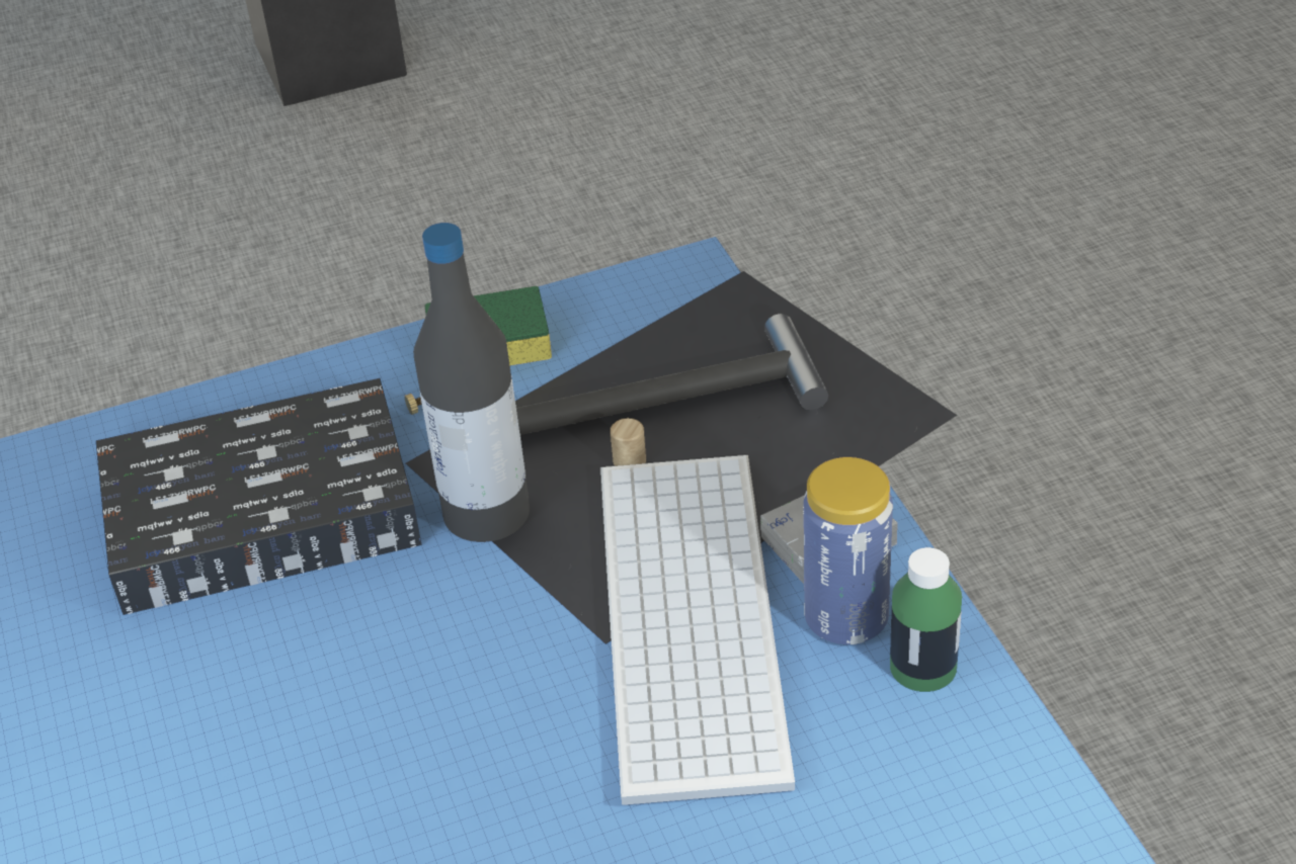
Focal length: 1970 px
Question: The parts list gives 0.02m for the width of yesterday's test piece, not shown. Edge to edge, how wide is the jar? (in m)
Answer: About 0.07m across.

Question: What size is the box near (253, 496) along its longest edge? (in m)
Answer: It's 0.25m long.

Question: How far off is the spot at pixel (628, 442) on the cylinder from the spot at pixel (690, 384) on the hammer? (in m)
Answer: Somewhere around 0.11m.

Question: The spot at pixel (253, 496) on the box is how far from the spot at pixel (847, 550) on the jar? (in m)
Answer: It comes to 0.52m.

